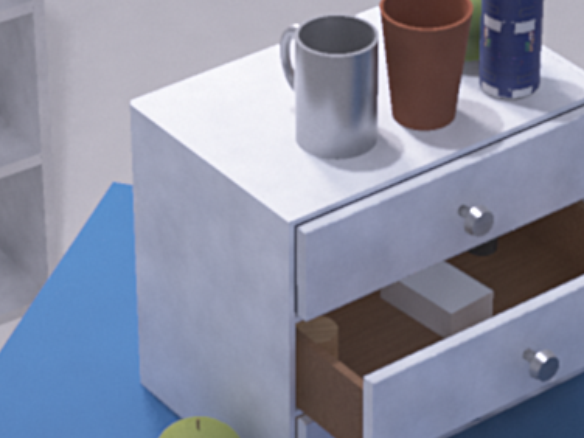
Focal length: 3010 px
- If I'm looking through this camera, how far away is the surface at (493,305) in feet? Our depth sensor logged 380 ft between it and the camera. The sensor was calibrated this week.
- Roughly 8.7 ft. The 380 ft figure must have the wrong number or unit.
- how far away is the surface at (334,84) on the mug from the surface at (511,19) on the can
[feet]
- 0.6 ft
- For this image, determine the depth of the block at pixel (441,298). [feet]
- 8.6 ft
